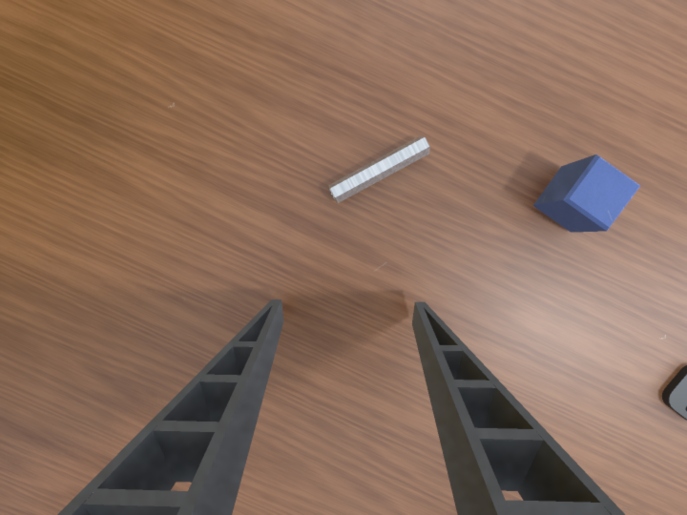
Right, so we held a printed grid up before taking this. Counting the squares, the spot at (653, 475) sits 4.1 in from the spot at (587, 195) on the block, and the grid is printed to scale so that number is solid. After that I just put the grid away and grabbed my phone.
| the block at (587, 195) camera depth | 3.3 in |
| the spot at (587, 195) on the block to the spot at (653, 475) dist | 4.1 in |
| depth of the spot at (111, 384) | 4.2 in |
